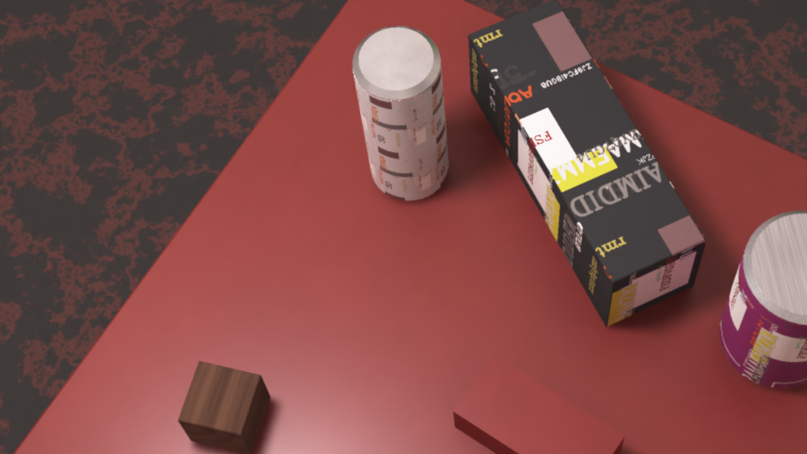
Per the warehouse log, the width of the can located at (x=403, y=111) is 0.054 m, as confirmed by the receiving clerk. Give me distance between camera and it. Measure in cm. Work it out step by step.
Actual size = 5.4 cm (given)
Edge pixels: (361, 116), (444, 110)
Size in the image = sqrt((444 - 361)**2 + (116 - 110)**2) = 83 px
Focal length ~ 1400 px
Depth = focal length * actual size / size in the image = 1400 * 5.4 / 83 = 91.1 cm
